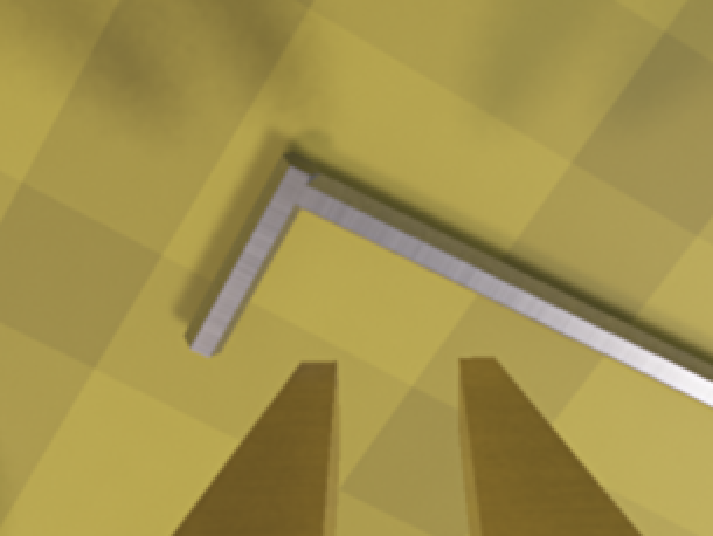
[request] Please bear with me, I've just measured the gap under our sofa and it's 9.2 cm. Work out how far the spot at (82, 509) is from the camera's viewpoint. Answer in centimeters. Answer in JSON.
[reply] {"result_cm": 17.7}
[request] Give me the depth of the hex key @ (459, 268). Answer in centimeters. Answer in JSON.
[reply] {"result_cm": 15.4}
